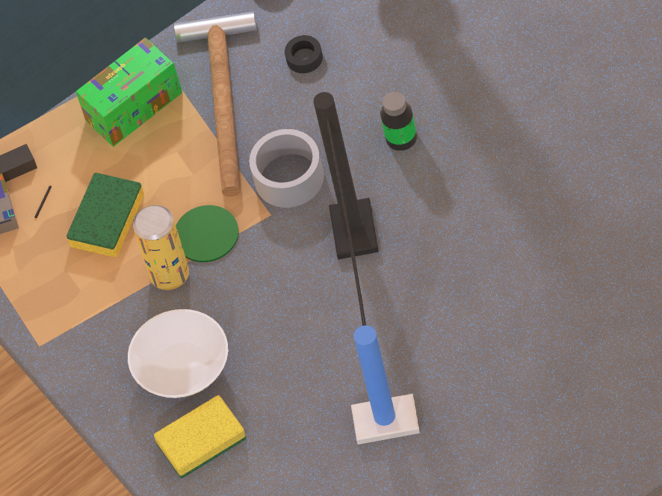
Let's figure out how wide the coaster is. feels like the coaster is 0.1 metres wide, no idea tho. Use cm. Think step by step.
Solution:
Distance ≈ 491.5 cm
Endpoints: (181, 241), (237, 224)
Apparent span = sqrt((237 - 181)^2 + (241 - 224)^2) = 59 px
Focal length ≈ 3710 px
Real span = distance * apparent span / focal length = 491.5 * 59 / 3710 = 7.8 cm
